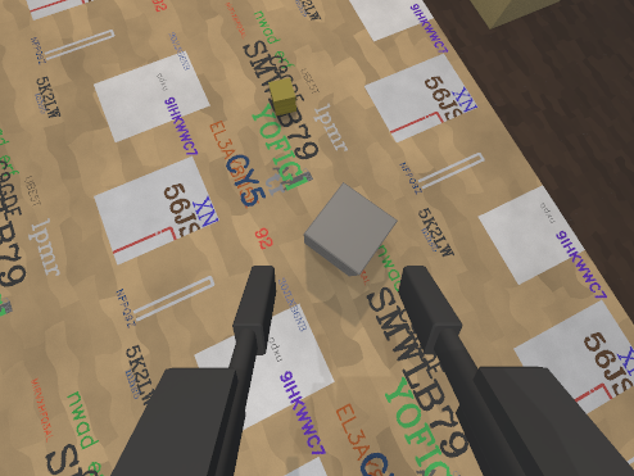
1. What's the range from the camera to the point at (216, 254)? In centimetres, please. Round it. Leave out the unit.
23
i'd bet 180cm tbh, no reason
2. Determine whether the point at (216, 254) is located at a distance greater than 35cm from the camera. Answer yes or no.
no
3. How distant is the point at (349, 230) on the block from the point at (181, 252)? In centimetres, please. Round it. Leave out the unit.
15
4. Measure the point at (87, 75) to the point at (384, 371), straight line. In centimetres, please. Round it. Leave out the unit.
39
